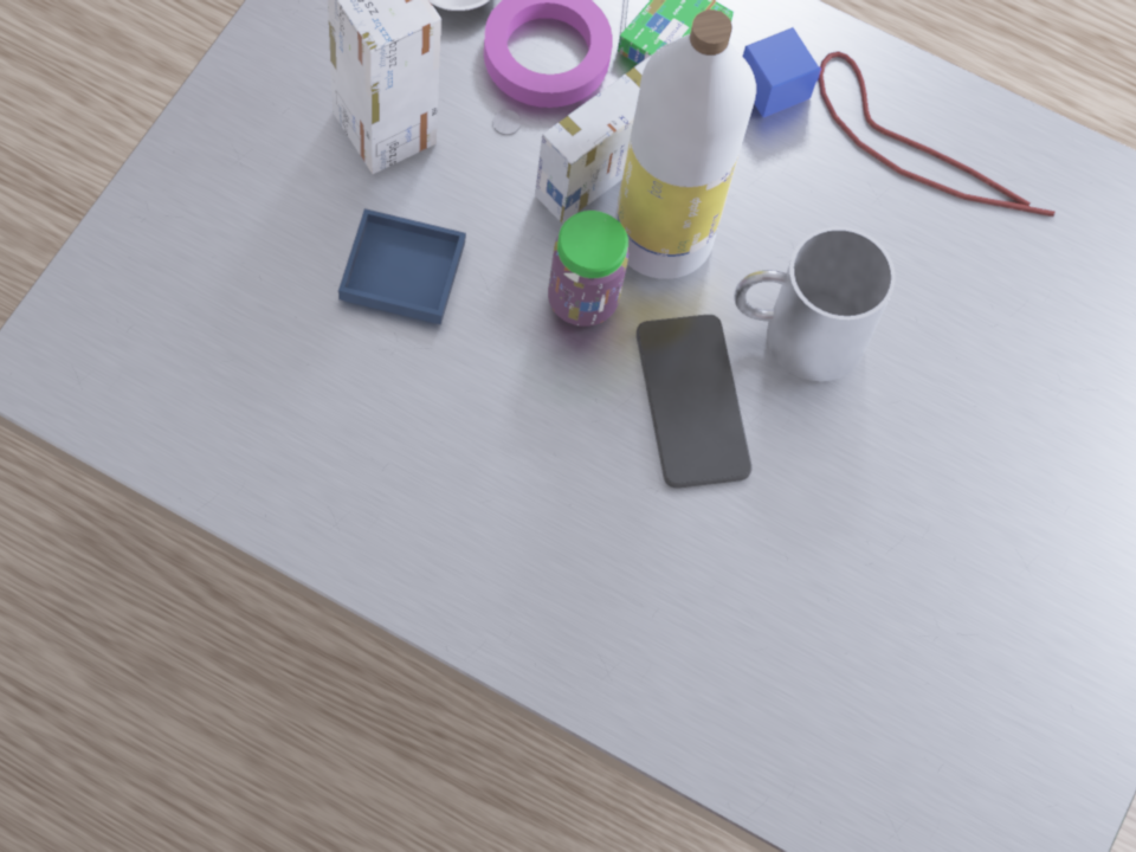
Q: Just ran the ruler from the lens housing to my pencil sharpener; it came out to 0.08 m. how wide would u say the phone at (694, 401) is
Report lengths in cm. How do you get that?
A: Distance from the camera ~ 177.2 cm
Endpoints: (650, 409), (736, 392)
Size in pixels = sqrt((736 - 650)**2 + (409 - 392)**2) = 88 px
Focal length ~ 2130 px
Actual size = distance from the camera * size in pixels / focal length = 177.2 * 88 / 2130 = 7.3 cm
